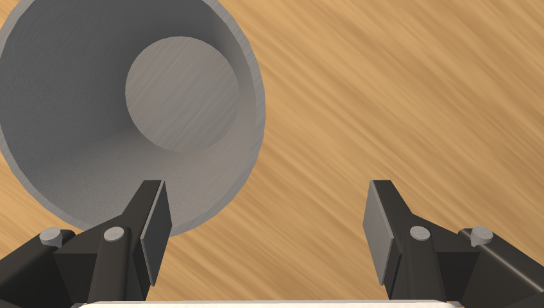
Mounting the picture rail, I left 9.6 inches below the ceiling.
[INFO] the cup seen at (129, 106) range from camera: 8 inches
